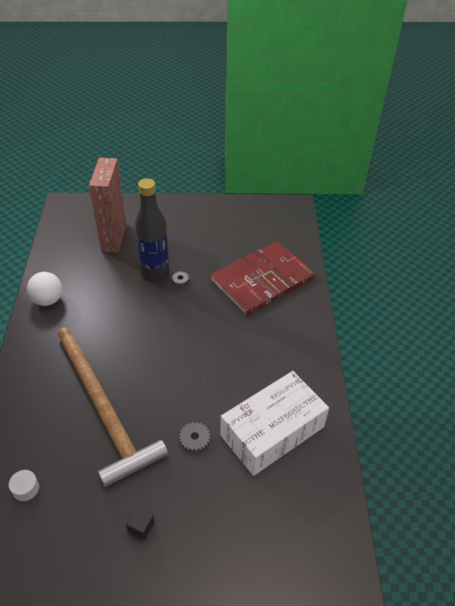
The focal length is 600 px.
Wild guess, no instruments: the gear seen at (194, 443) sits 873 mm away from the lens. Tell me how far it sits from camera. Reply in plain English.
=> In camera coordinates, the gear seen at (194, 443) has a depth of 985 mm.
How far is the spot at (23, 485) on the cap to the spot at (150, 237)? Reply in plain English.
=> A straight line from the spot at (23, 485) on the cap to the spot at (150, 237) would be 497 mm long.
